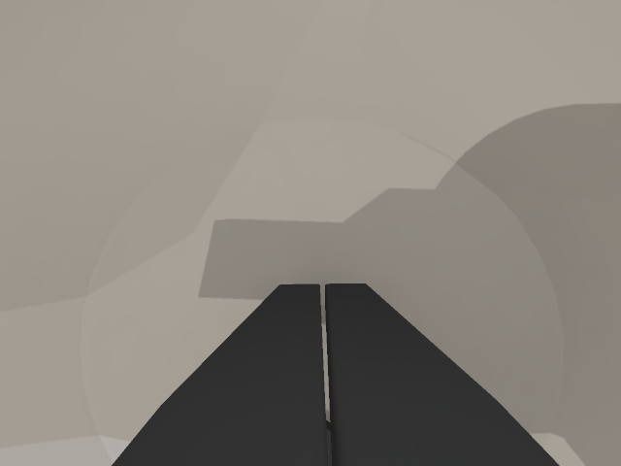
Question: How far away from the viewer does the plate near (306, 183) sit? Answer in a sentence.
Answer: The camera is separated from the plate near (306, 183) by 8.9 centimetres.

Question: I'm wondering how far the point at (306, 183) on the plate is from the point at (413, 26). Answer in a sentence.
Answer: Measured in 3D, the distance from the point at (306, 183) on the plate to the point at (413, 26) is 3.4 centimetres.

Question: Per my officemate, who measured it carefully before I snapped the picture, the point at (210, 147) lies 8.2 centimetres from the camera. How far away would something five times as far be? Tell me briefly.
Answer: It works out to 41 centimetres.

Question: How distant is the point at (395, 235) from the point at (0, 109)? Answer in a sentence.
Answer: From the point at (0, 109) to the point at (395, 235) it is 7.1 centimetres.

